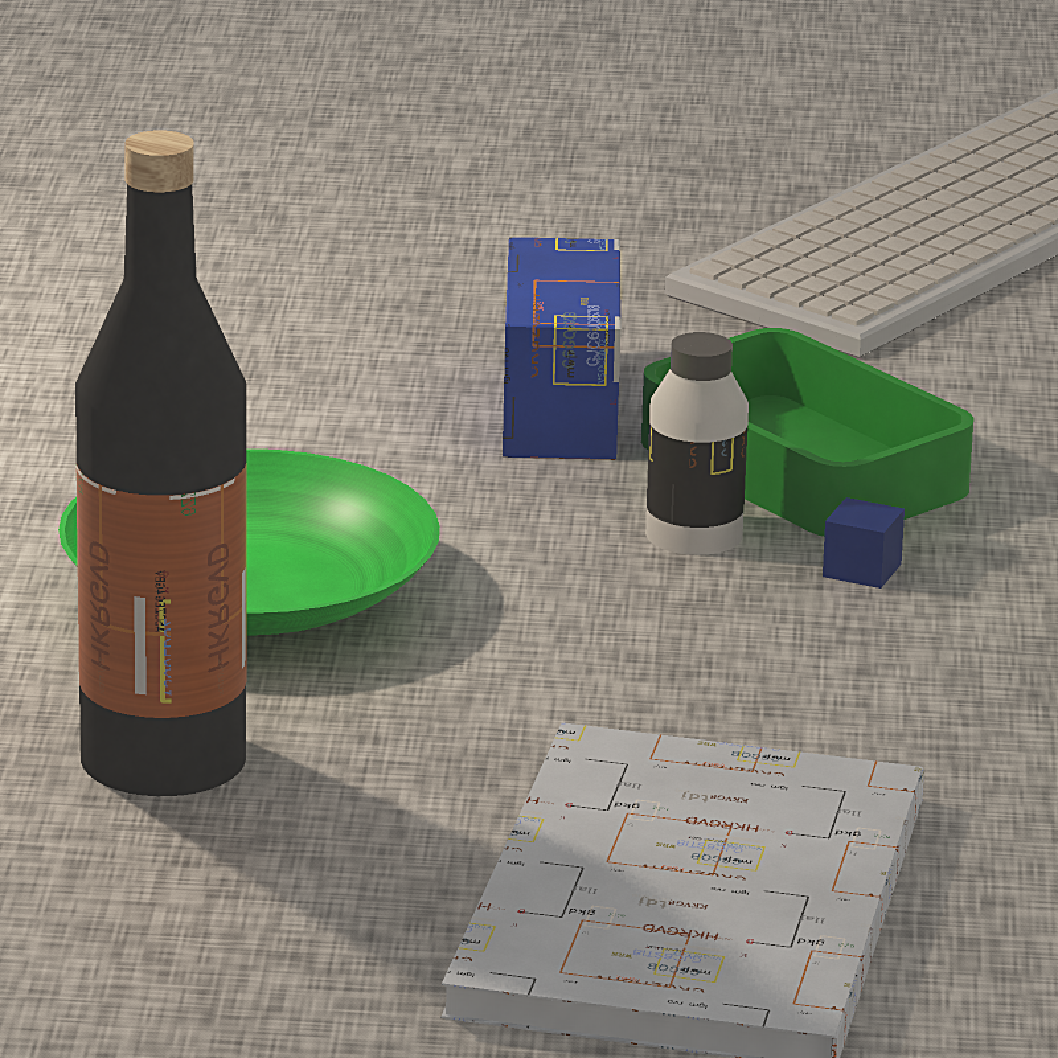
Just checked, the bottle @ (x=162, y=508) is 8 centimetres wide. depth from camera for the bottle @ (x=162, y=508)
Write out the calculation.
True span ≈ 8.0 cm (as stated)
Opposite edges: (77, 464), (246, 462)
Span in pixels = √((246 - 77)² + (464 - 462)²) = 169 px
Focal length ≈ 5360 px
Distance = focal length × true span / span in pixels = 5360 × 8.0 / 169 = 253.7 cm
